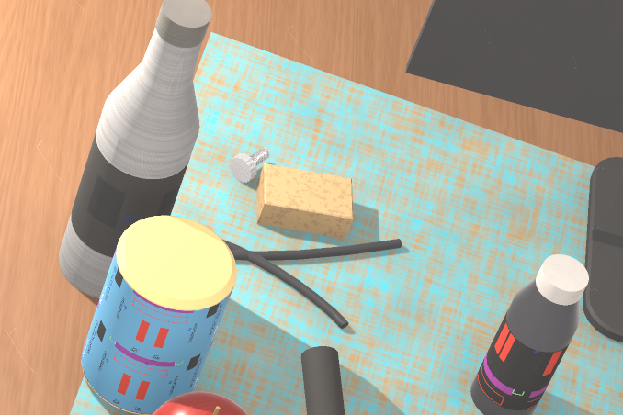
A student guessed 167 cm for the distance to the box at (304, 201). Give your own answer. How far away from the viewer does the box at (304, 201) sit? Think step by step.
Physical span ≈ 6.4 cm
Edge pixels: (257, 192), (352, 209)
Span in the image = √((352 − 257)² + (209 − 192)²) = 97 px
Focal length ≈ 2830 px
Distance = focal length × physical span / span in the image = 2830 × 6.4 / 97 = 186.7 cm
